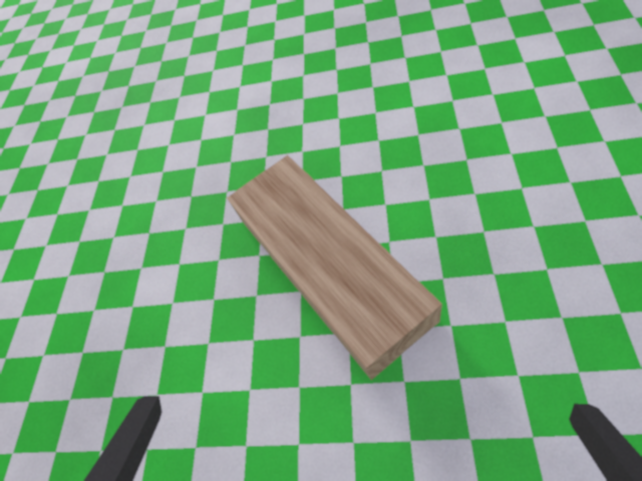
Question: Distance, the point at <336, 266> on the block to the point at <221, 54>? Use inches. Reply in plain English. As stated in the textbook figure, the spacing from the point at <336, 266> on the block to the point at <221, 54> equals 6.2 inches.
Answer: I'll go with the given 6.2 inches.

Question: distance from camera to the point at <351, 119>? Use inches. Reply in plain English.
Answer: The depth is 7.5 inches.

